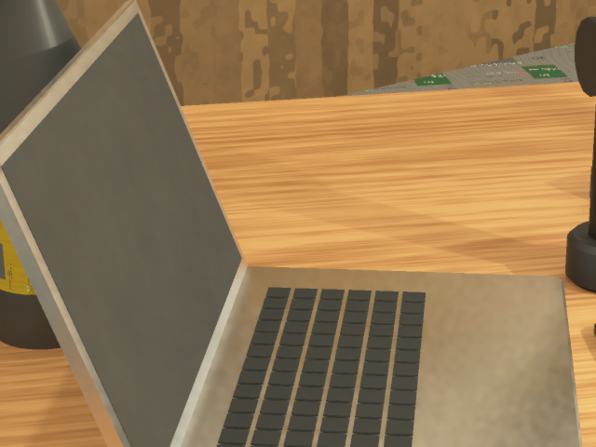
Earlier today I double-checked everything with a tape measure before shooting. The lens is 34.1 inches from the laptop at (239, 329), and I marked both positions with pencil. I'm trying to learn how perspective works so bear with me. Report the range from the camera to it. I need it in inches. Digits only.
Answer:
34.1
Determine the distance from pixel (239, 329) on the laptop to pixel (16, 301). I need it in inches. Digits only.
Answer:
4.9
